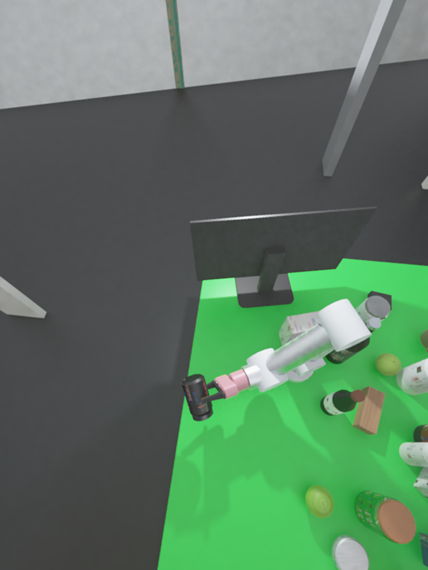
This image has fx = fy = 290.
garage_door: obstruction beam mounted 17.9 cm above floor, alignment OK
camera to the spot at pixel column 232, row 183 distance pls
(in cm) About 231.9 cm
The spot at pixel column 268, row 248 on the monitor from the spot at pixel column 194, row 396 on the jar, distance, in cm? About 49.2 cm
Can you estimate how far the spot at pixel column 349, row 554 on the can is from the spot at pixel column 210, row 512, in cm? About 37 cm
